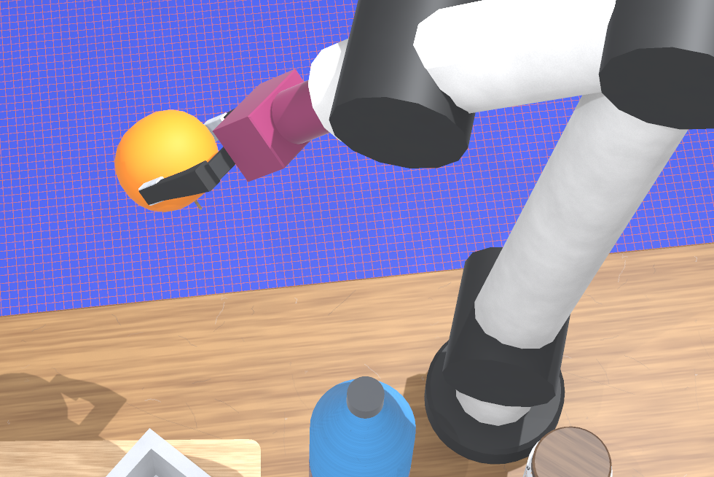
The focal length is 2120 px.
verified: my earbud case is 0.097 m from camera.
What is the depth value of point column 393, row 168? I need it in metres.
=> 2.87 m
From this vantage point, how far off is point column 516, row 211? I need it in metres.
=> 2.84 m
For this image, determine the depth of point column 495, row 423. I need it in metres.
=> 1.97 m
